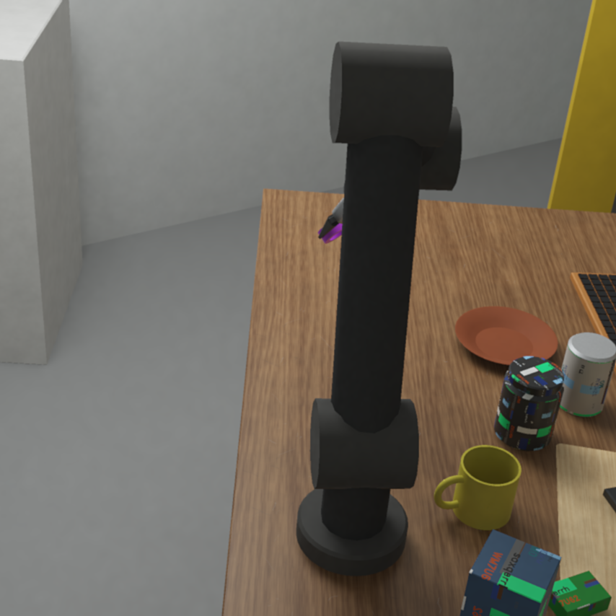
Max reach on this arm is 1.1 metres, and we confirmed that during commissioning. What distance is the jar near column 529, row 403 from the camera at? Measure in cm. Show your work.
Physical size ≈ 13.5 cm
Opposite edges: (519, 450), (539, 357)
Size in the image = √((539 − 519)² + (450 − 357)²) = 95 px
Focal length ≈ 1070 px
Depth = focal length × physical size ÷ size in the image = 1070 × 13.5 ÷ 95 = 152.1 cm
